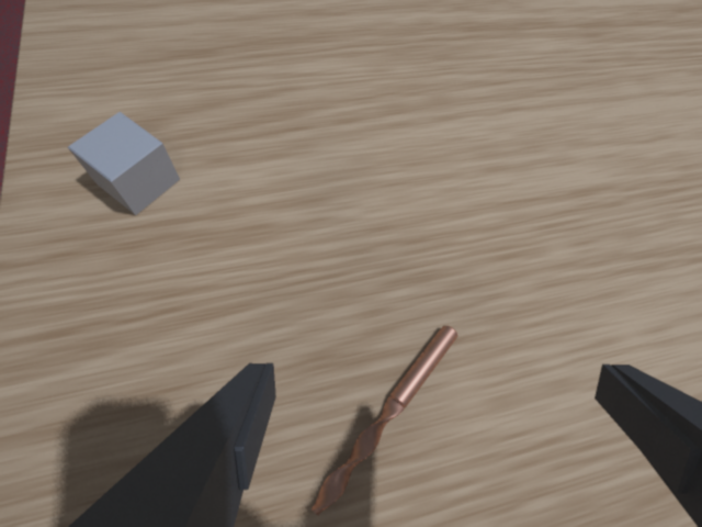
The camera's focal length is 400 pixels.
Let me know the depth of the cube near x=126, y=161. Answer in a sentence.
The depth of the cube near x=126, y=161 is 8.2 inches.

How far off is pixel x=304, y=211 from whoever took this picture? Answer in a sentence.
The range from the camera to pixel x=304, y=211 is 9.6 inches.

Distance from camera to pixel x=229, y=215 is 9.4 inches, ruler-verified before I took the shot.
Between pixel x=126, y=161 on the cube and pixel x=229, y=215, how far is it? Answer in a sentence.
The straight-line distance between pixel x=126, y=161 on the cube and pixel x=229, y=215 is 2.3 inches.

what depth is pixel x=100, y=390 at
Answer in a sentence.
In camera coordinates, pixel x=100, y=390 has a depth of 7.6 inches.

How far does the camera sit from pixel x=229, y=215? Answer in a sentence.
The z-distance from the camera to pixel x=229, y=215 is 9.4 inches.

